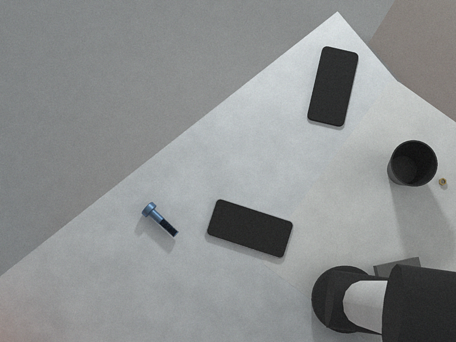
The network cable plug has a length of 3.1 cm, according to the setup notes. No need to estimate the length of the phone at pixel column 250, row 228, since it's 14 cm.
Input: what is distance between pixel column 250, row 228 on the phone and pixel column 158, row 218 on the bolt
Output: 16 cm
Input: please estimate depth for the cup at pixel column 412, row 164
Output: 129 cm
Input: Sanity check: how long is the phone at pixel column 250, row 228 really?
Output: 14 cm
